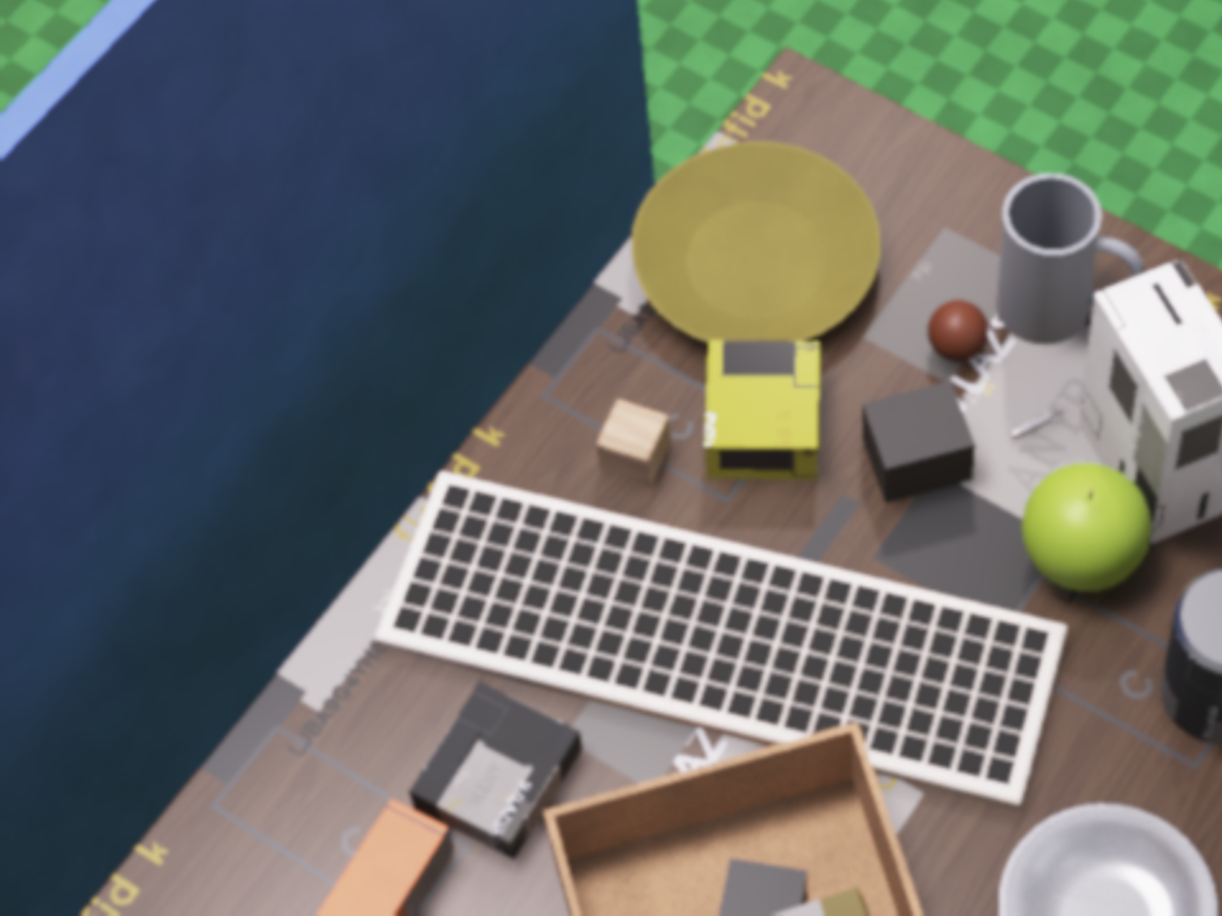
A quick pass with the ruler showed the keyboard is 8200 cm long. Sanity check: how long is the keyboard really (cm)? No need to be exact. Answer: 8200 cm can't be right. It looks like about 43 cm.
